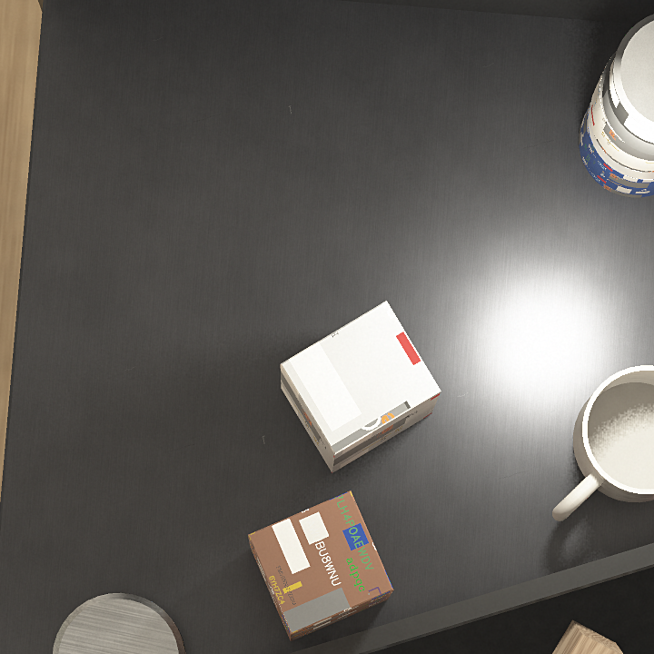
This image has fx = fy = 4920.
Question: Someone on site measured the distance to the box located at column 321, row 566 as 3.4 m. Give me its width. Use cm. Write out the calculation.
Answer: Distance = 340.0 cm (from the question)
Edges: (267, 588), (373, 543)
Span in pixels = sqrt((373 - 267)^2 + (588 - 543)^2) = 115 px
True span = distance * span in pixels / focal length = 340.0 * 115 / 4920 = 7.9 cm
